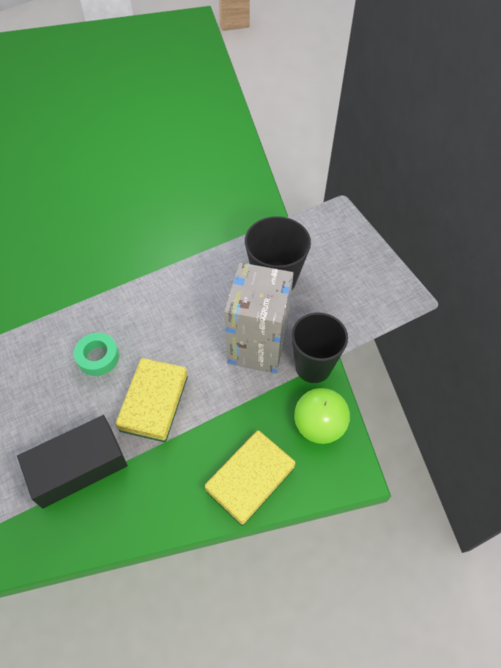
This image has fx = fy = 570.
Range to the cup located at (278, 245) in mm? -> About 829 millimeters
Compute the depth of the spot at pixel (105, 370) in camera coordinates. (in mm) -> About 755 millimeters
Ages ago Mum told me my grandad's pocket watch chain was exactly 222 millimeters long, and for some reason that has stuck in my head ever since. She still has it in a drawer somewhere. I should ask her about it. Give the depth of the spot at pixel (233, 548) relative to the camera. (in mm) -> About 1348 millimeters
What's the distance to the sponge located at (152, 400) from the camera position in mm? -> About 714 millimeters
